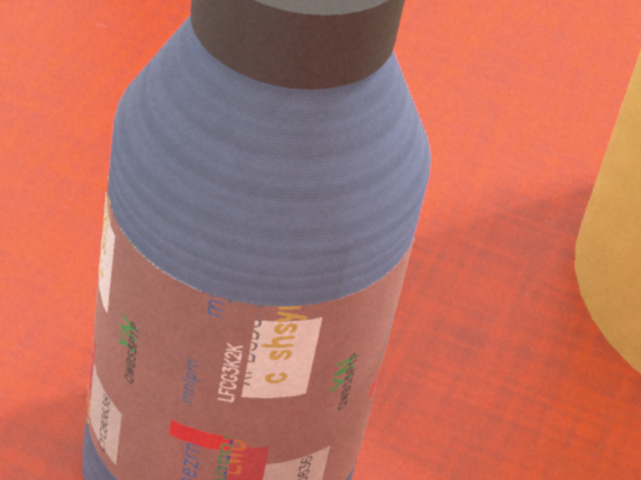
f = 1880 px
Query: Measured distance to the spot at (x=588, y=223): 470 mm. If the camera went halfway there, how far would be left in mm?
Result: Going by the figure you gave, it's 235 mm.
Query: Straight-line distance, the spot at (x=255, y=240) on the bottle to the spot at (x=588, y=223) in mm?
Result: A straight line from the spot at (x=255, y=240) on the bottle to the spot at (x=588, y=223) would be 164 mm long.
